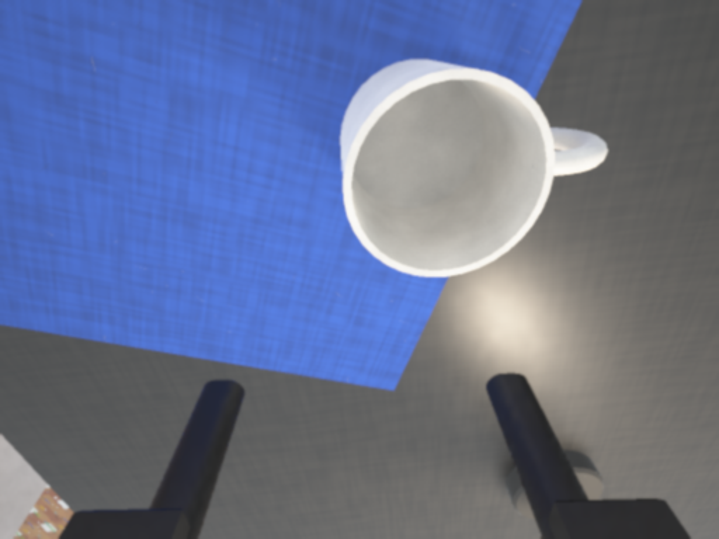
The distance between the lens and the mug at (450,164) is 21.8cm.
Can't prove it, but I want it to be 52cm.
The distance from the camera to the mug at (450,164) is 21.8cm.
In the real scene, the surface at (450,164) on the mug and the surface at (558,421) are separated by 27.1cm, point to point.
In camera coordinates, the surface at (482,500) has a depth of 41.1cm.
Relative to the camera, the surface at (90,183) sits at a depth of 21.6cm.
